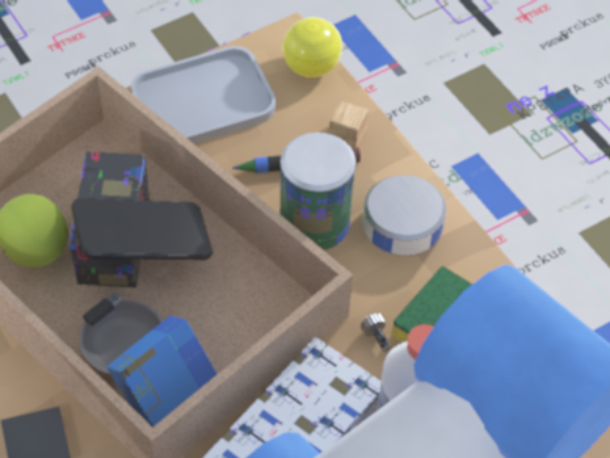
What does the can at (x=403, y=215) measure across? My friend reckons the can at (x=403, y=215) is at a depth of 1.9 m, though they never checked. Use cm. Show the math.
Distance: about 140.3 cm
Edge pixels: (364, 207), (442, 223)
Apparent span = sqrt((442 - 364)^2 + (223 - 207)^2) = 80 px
Focal length: about 1360 px
Actual span = distance * apparent span / focal length = 140.3 * 80 / 1360 = 8.3 cm
